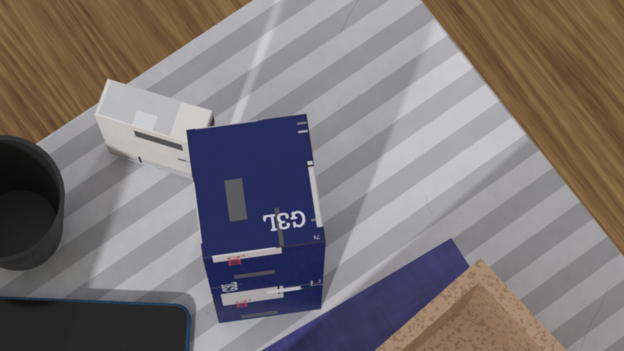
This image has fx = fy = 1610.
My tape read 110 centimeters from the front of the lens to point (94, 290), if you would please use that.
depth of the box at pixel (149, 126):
103.7 centimeters
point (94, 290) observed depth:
110 centimeters
